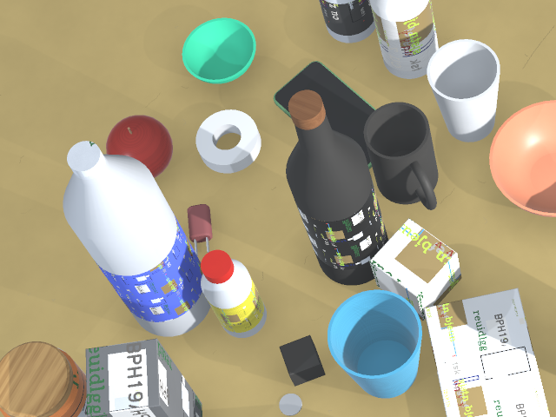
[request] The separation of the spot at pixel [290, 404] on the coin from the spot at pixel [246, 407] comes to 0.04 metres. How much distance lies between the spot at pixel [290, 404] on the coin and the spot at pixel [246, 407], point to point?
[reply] 0.04 metres.
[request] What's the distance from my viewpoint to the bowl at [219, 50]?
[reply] 1.48 metres.
